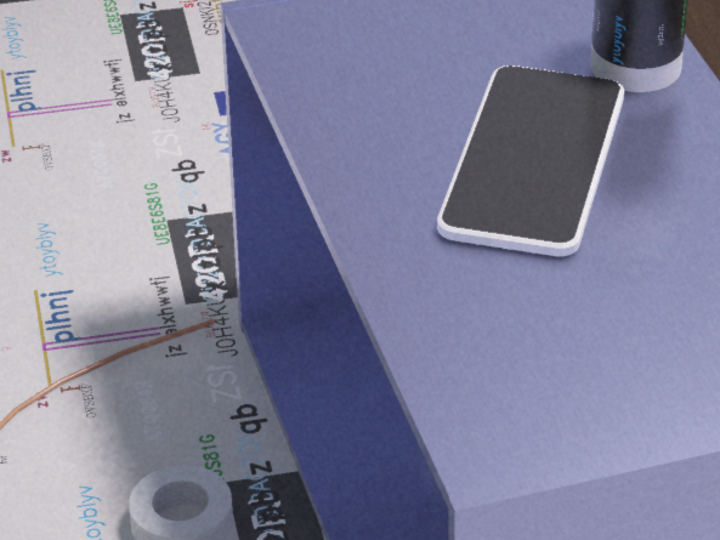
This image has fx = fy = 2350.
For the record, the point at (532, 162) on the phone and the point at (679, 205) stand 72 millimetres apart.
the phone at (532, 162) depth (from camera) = 1105 millimetres
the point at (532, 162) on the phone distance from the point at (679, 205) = 72 millimetres
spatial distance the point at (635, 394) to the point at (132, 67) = 665 millimetres
